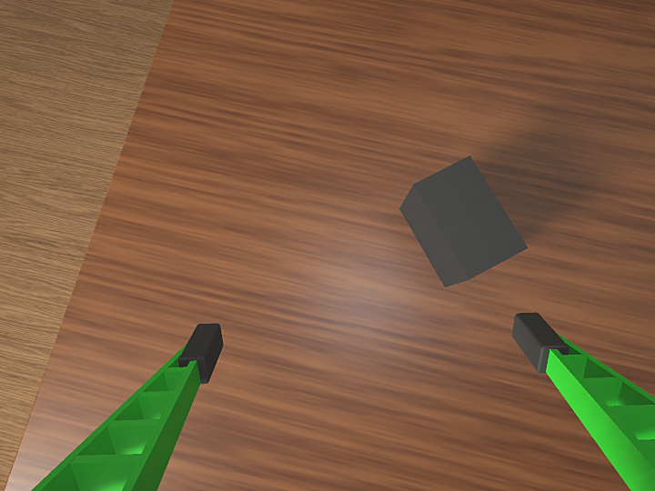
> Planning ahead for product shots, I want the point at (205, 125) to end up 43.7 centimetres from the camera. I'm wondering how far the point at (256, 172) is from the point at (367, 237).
9.6 centimetres.
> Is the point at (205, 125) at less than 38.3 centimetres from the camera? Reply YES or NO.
YES.
